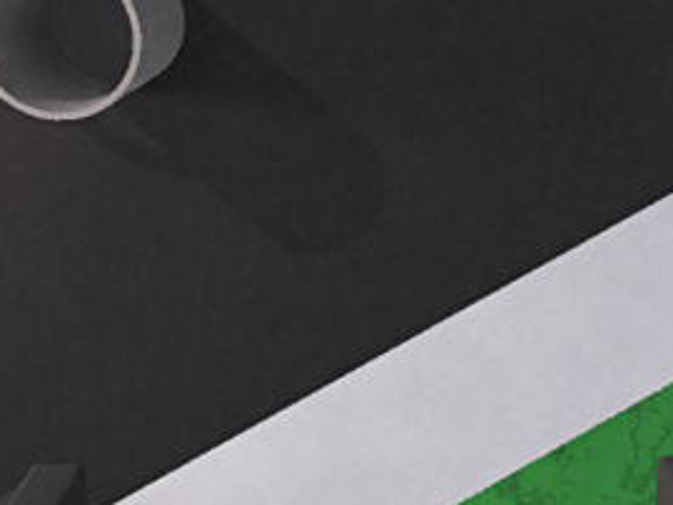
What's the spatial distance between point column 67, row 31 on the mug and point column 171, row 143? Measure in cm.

8

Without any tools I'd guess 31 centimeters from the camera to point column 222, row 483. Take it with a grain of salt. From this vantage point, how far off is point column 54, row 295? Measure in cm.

47

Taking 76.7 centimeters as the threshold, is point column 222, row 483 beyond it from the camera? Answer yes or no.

No.

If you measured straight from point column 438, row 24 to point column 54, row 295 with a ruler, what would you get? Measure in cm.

26.7

